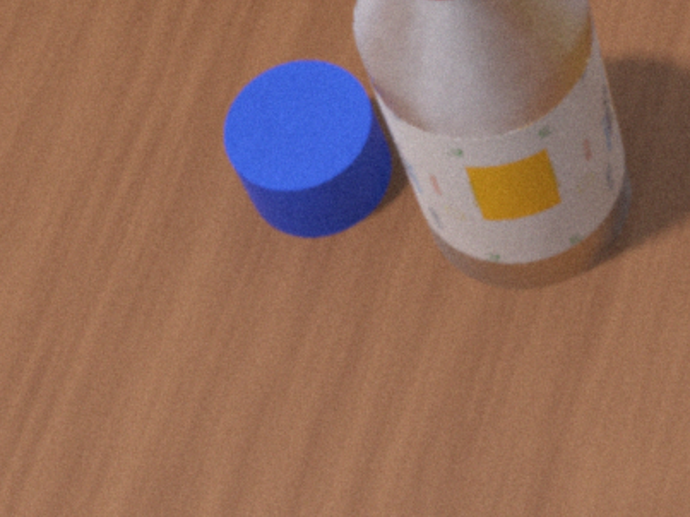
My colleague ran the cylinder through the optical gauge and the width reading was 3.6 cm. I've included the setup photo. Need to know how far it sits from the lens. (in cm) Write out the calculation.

Physical span = 3.6 cm (from the question)
Endpoints: (241, 183), (373, 117)
Span in pixels = √((373 - 241)² + (183 - 117)²) = 148 px
Focal length ≈ 2180 px
Depth = focal length × physical span / span in pixels = 2180 × 3.6 / 148 = 53.0 cm
